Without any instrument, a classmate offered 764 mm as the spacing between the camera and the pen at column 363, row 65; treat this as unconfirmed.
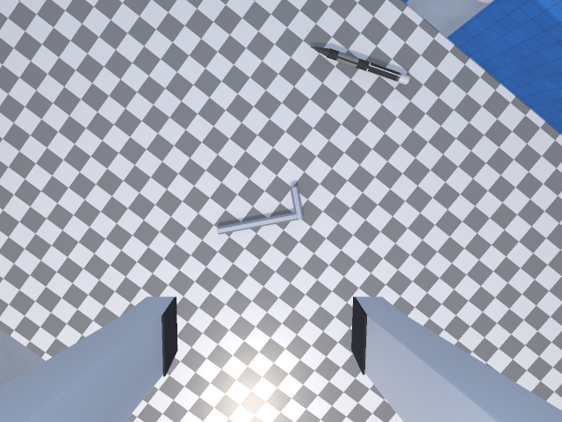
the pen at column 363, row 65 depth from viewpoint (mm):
378
